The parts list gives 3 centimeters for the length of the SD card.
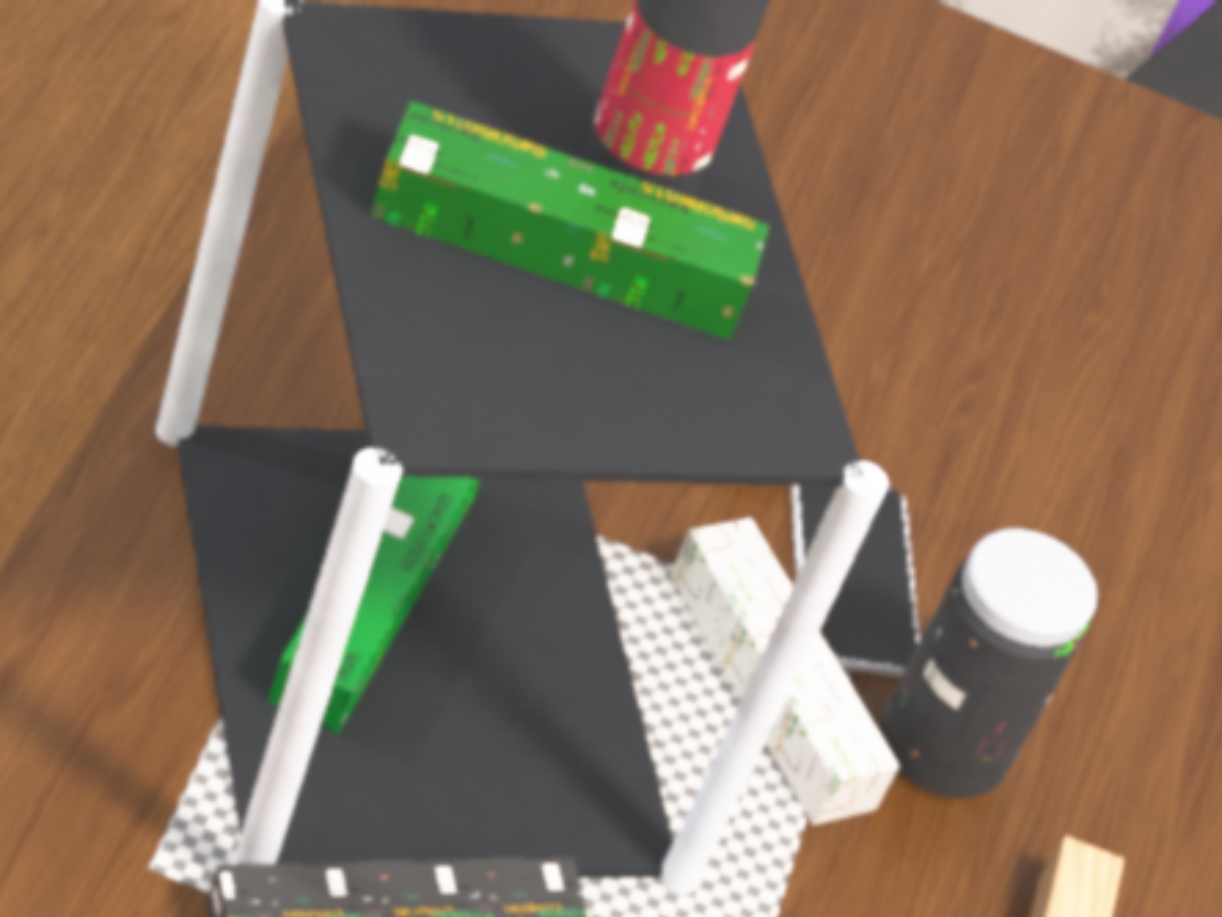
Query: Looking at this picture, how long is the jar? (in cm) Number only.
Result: 16
